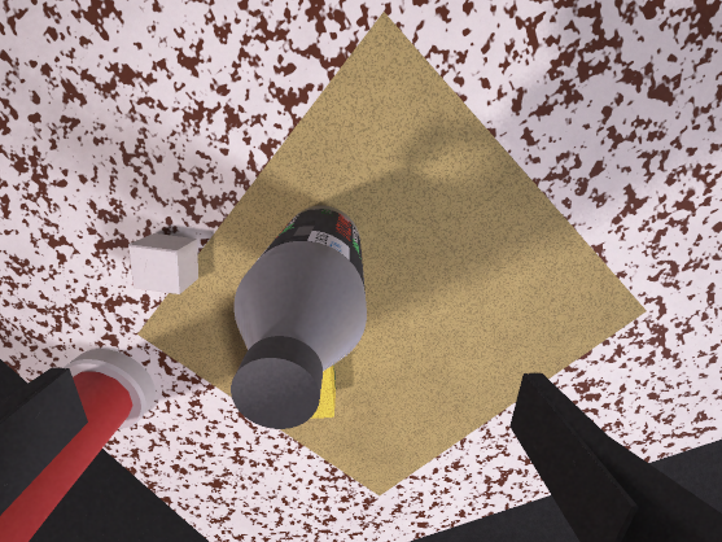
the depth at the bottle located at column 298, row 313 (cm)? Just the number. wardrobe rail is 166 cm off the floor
13
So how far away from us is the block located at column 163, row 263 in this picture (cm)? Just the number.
24
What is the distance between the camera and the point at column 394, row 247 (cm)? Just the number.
28
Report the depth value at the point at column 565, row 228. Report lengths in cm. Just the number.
28
